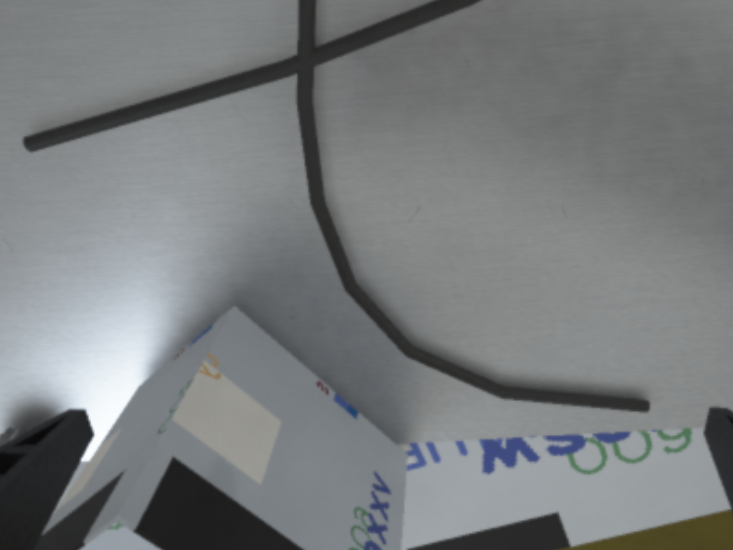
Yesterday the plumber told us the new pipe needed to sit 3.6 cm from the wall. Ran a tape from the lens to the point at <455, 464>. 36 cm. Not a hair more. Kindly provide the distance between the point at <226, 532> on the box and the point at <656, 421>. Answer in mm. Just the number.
224
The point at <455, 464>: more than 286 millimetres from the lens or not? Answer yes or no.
yes
